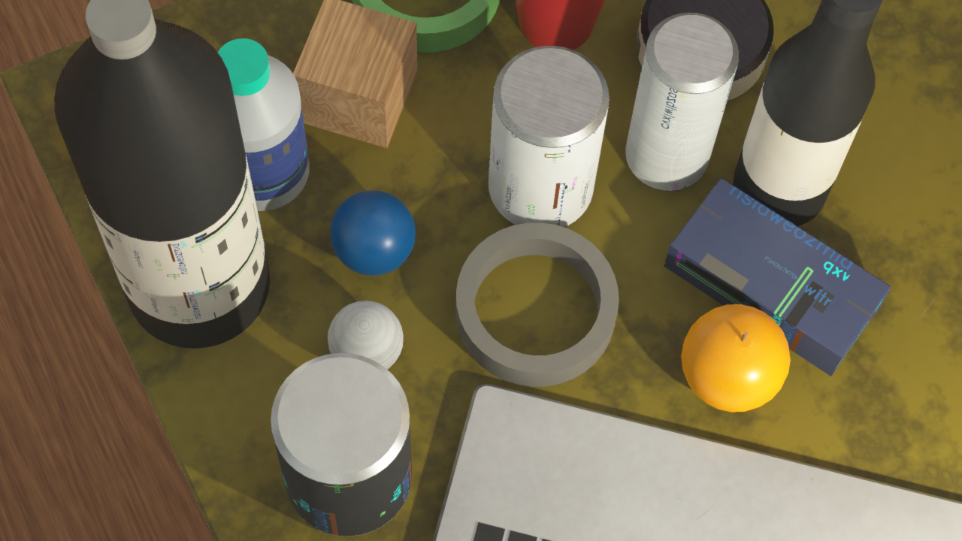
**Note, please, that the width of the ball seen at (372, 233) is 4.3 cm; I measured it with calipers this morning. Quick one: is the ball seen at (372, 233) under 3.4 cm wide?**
No.

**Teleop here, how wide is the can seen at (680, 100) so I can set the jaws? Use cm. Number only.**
4.3

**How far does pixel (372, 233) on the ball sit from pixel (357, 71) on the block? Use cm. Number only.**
8.9

